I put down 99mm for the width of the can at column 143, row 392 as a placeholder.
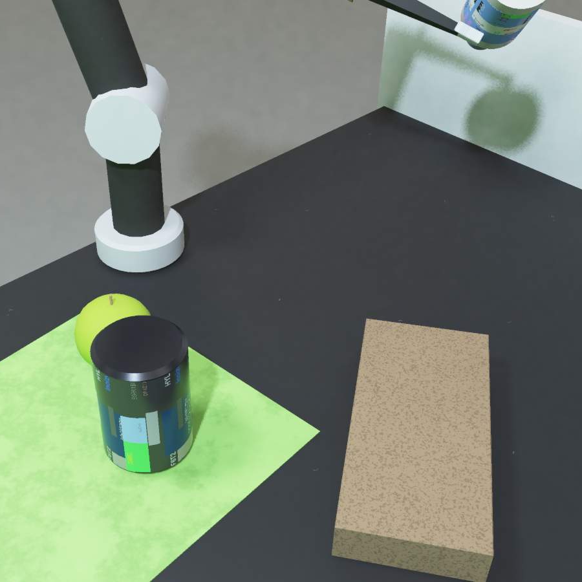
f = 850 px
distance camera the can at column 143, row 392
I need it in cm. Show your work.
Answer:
Physical span ≈ 7.1 cm
Edge pixels: (96, 397), (190, 391)
Span in the image = √((190 − 96)² + (397 − 391)²) = 94 px
Depth = focal length × physical span ÷ span in the image = 850 × 7.1 ÷ 94 = 64.2 cm
